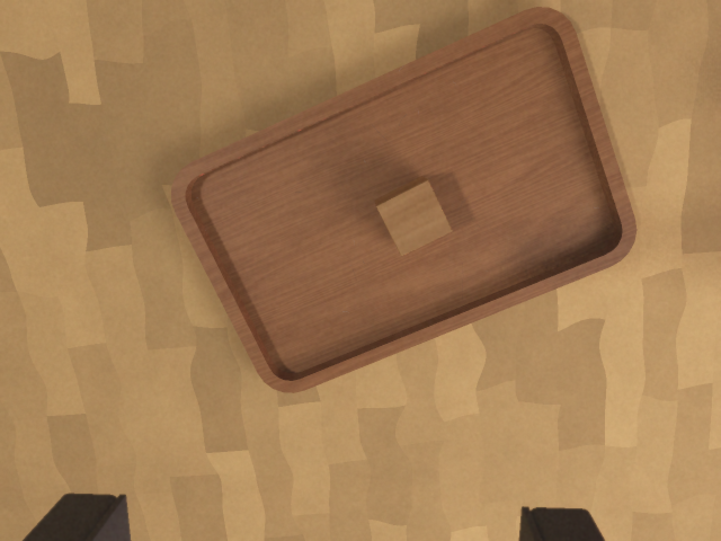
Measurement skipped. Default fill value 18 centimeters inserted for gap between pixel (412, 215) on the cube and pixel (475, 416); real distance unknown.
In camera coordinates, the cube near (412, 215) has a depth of 27.8 centimeters.
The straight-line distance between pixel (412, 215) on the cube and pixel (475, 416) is 14.1 centimeters.
